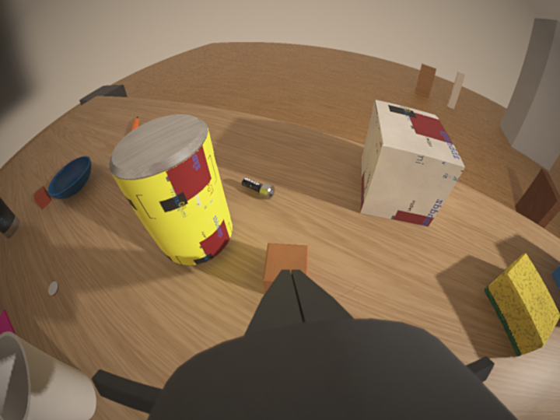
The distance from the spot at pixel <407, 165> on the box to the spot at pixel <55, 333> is 373 millimeters.
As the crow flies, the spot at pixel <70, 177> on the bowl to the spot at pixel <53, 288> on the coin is 211 millimeters.
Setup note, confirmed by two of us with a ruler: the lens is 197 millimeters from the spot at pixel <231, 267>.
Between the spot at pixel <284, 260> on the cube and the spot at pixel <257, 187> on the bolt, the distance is 103 millimeters.
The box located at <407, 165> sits 176 millimeters from the camera.
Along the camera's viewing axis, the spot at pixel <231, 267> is 197 millimeters out.
